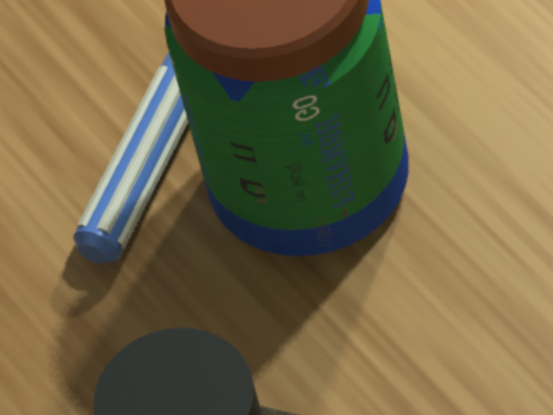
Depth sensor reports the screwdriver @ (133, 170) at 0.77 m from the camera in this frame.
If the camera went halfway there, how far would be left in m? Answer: 0.385
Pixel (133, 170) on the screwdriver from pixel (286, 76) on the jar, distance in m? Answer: 0.08
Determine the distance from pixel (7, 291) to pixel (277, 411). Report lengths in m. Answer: 0.289
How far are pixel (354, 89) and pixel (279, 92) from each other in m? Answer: 0.019
